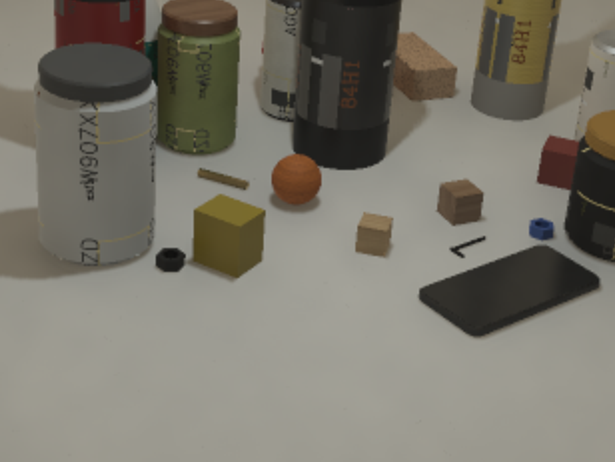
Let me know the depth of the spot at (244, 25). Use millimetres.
1477 mm
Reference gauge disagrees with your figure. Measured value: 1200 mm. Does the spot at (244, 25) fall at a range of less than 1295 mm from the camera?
Yes
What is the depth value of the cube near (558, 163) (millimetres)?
939 mm
